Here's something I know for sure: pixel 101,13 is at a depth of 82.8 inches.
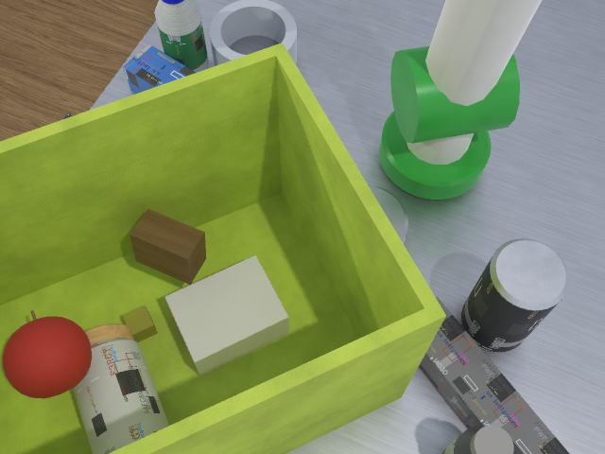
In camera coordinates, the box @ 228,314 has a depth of 24.6 inches.
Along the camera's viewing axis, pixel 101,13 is 82.8 inches out.
